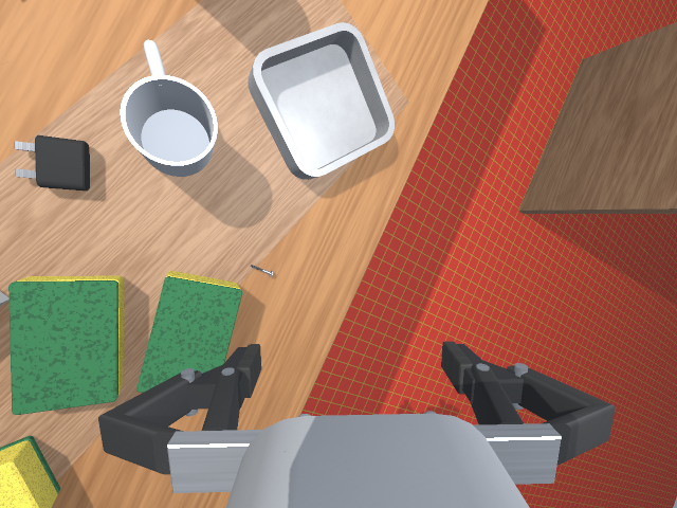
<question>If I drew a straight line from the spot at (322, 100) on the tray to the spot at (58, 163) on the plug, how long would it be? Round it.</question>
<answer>26 centimetres.</answer>
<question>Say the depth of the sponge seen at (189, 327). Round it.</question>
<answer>30 centimetres.</answer>
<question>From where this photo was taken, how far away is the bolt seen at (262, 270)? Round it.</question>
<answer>36 centimetres.</answer>
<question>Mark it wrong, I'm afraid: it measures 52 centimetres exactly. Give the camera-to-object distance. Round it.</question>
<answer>52 centimetres.</answer>
